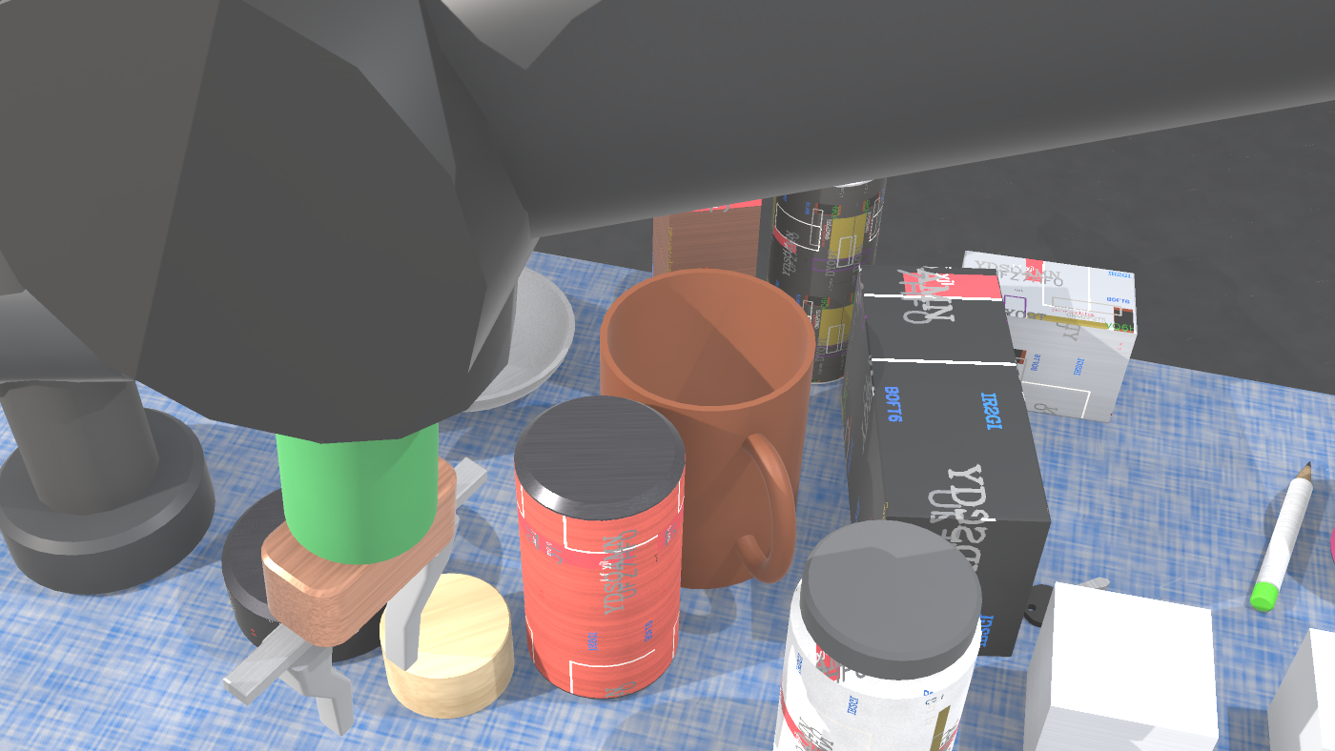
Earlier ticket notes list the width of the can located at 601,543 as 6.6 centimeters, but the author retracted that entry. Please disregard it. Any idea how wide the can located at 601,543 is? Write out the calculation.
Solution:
Depth: about 57.6 cm
Edge pixels: (521, 547), (681, 547)
Size in pixels = 681 - 521 = 160 px
Focal length: about 1470 px
Real size = depth * size in pixels / focal length = 57.6 * 160 / 1470 = 6.3 cm
